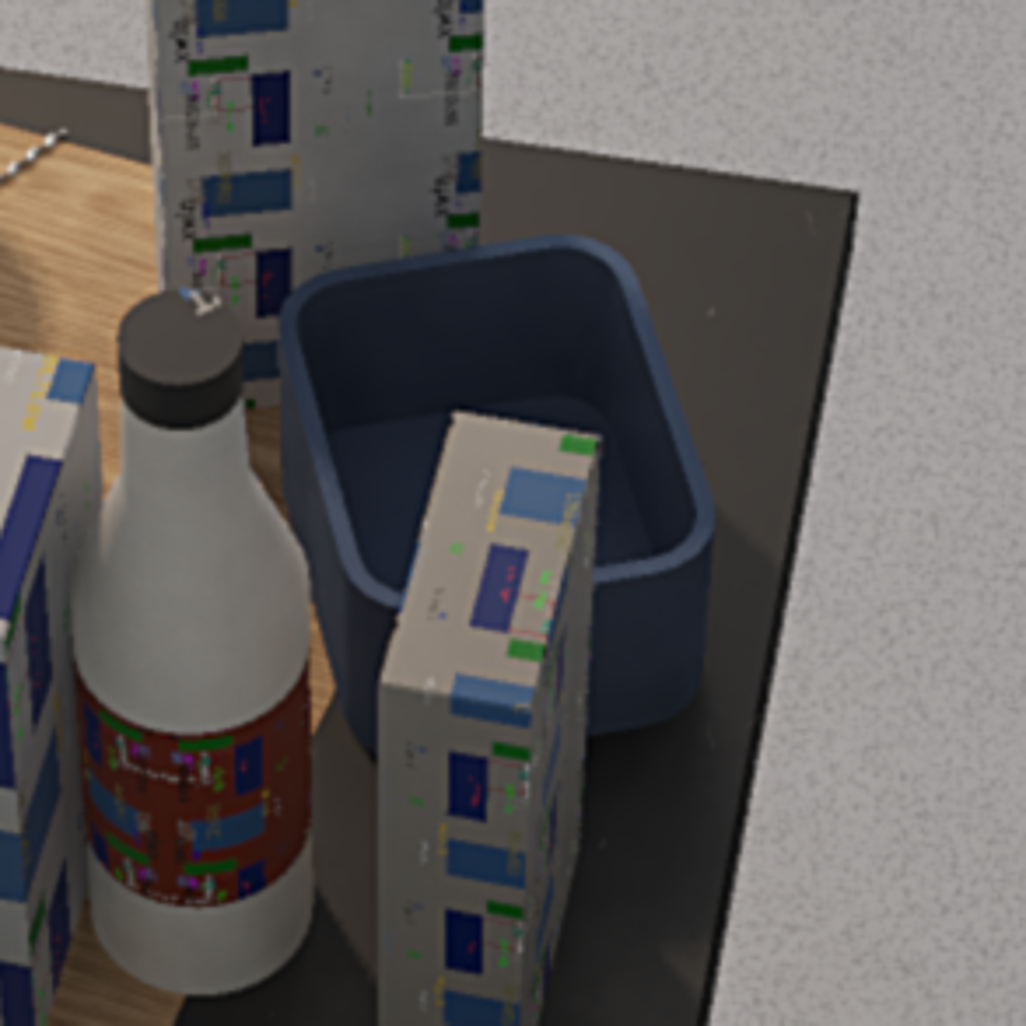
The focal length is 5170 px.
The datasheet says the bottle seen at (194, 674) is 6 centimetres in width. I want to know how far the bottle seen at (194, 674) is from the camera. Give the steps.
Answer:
True size = 6.0 cm (from the question)
Endpoints: (76, 648), (310, 636)
Size in pixels = sqrt((310 - 76)^2 + (648 - 636)^2) = 234 px
Distance = focal length * true size / size in pixels = 5170 * 6.0 / 234 = 132.6 cm
